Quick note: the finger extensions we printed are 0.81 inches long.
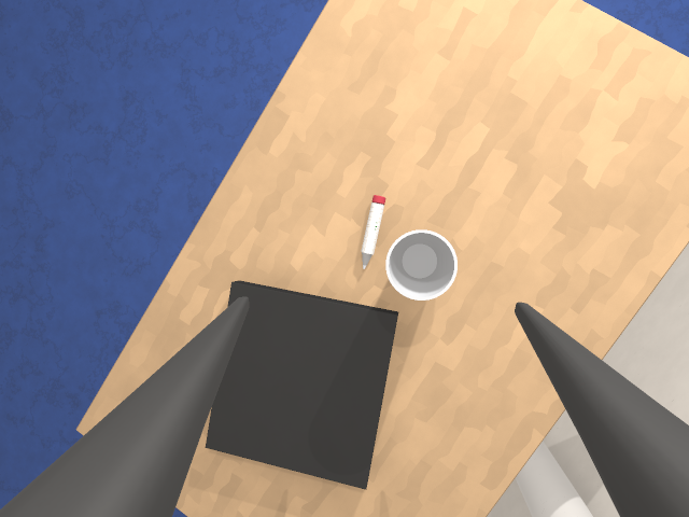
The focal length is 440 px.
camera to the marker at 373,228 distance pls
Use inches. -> 20.6
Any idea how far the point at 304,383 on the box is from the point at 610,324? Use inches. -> 14.3
